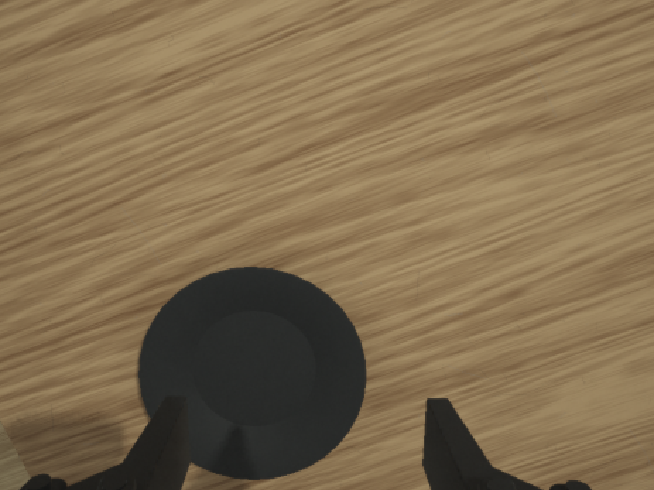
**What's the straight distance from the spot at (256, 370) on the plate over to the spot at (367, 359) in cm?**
7.9 cm

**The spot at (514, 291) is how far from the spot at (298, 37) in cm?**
22.1 cm

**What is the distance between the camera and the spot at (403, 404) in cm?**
37 cm

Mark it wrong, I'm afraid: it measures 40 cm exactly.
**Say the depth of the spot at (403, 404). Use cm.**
40 cm

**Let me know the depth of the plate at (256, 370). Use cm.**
38.3 cm

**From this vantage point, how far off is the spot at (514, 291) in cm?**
38.8 cm

